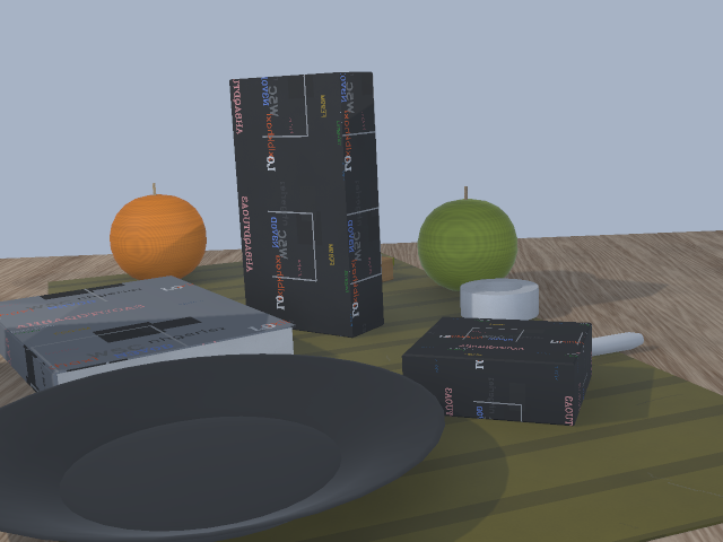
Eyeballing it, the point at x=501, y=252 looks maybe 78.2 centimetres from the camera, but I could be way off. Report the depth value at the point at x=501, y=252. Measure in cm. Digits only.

65.8

